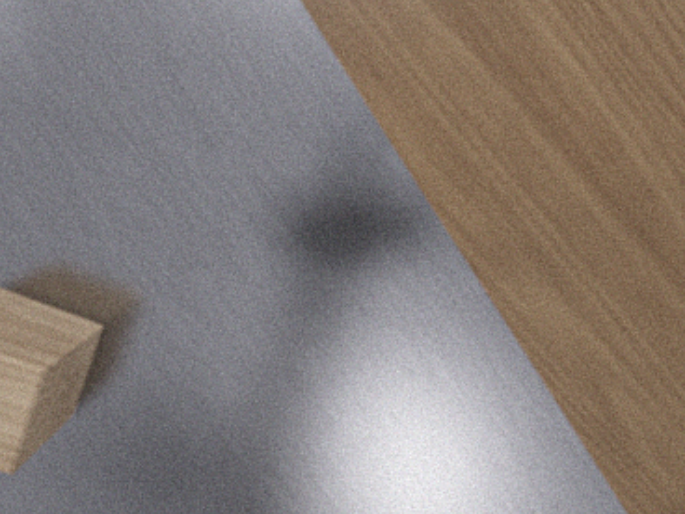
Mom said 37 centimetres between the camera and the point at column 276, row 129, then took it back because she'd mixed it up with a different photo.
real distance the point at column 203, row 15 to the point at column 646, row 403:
21.2 centimetres
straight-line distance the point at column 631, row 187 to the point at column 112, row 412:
20.6 centimetres
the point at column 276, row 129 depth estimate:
18.1 centimetres
